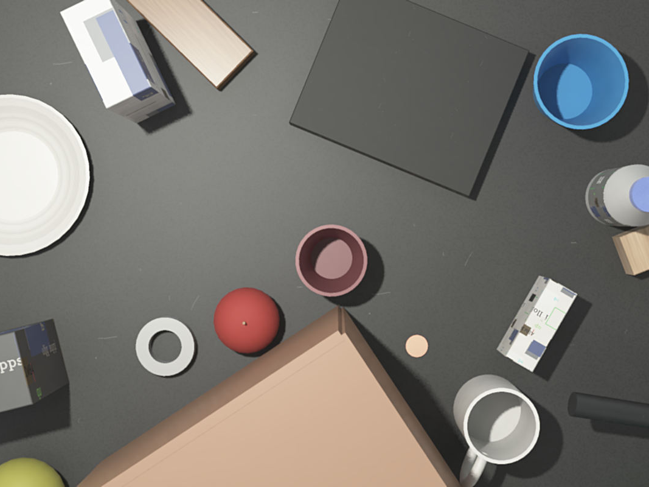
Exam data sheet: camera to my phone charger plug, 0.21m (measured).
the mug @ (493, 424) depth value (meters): 1.3
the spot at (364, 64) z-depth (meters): 1.3
